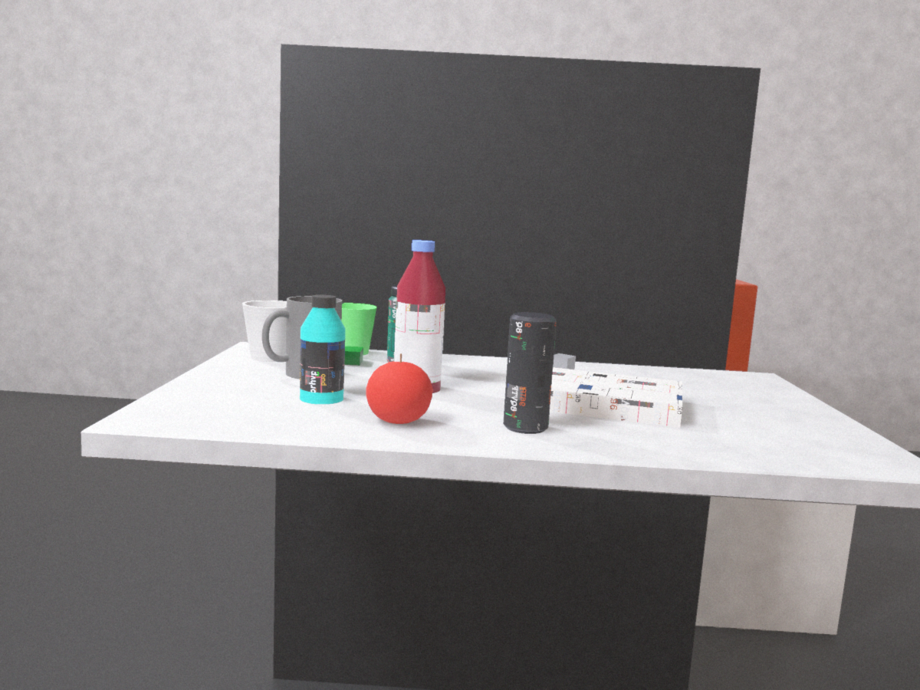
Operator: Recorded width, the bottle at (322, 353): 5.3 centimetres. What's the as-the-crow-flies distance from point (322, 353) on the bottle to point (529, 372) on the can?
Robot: It comes to 26 centimetres.
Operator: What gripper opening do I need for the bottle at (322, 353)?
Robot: That's given as 5.3 centimetres.
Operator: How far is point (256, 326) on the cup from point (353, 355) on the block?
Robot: I get 15.2 centimetres.
